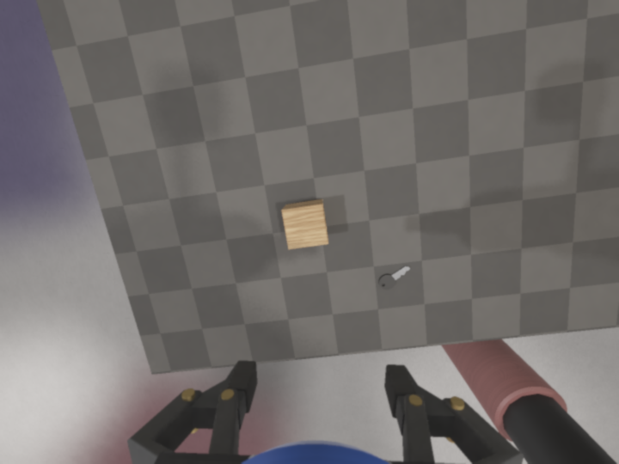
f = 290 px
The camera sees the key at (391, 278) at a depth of 13.7 inches.
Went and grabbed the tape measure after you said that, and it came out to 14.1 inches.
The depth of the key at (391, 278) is 14.1 inches.
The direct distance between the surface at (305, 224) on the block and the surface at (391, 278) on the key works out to 5.3 inches.
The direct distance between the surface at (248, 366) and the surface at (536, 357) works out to 57 inches.
